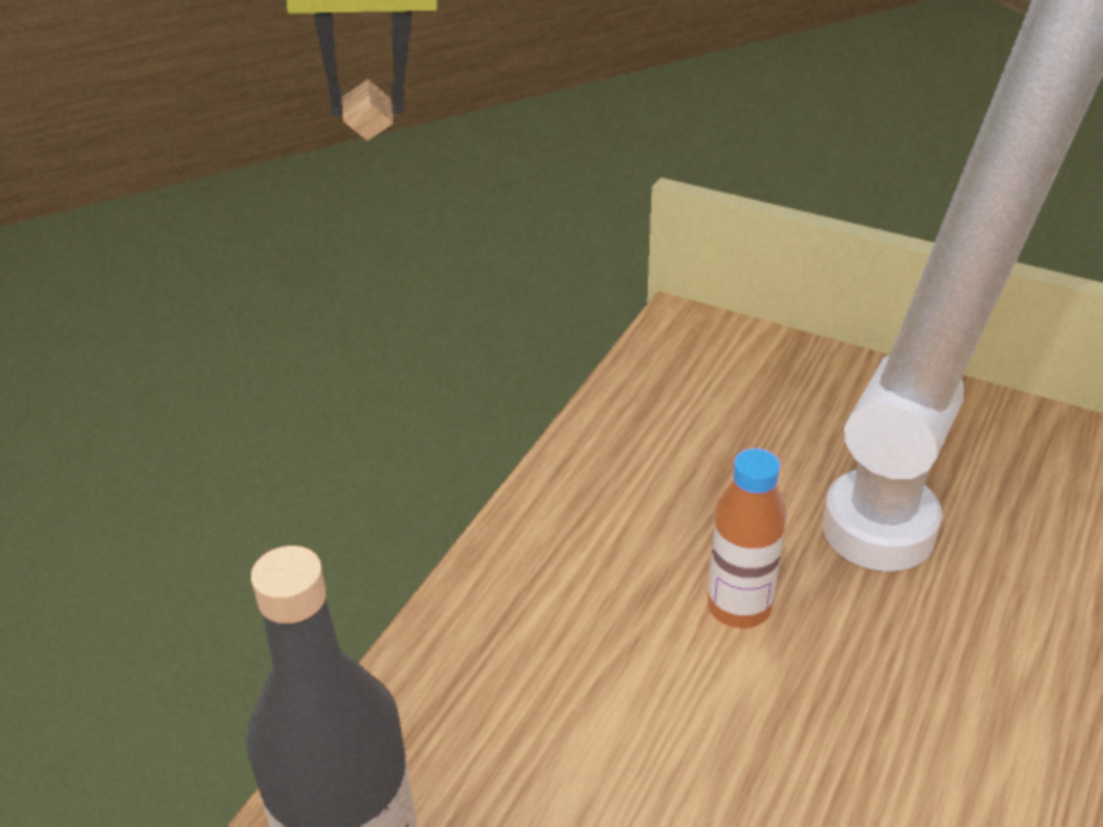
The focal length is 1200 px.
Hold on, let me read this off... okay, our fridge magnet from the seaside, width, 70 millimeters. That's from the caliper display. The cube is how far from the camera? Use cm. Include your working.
Real size ≈ 3.6 cm
Edge pixels: (349, 123), (385, 97)
Size in pixels = sqrt((385 - 349)^2 + (123 - 97)^2) = 44 px
Depth = focal length * real size / size in pixels = 1200 * 3.6 / 44 = 98.2 cm
